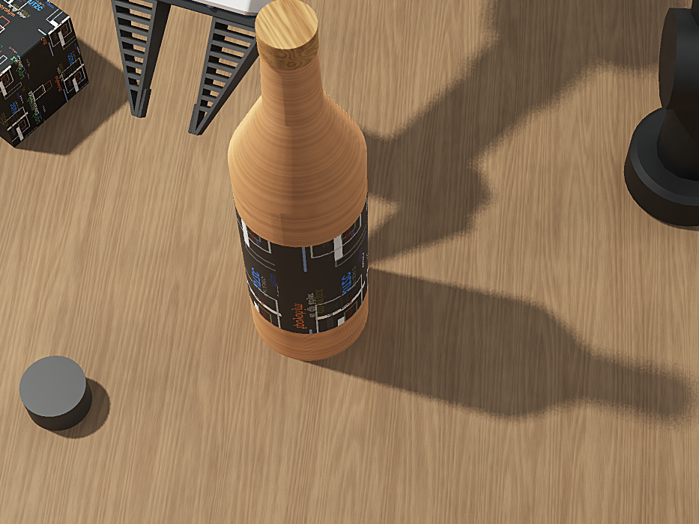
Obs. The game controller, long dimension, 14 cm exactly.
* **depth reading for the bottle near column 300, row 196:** 78.8 cm.
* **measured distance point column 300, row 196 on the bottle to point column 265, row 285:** 10.9 cm.
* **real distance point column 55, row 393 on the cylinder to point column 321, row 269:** 19.7 cm.
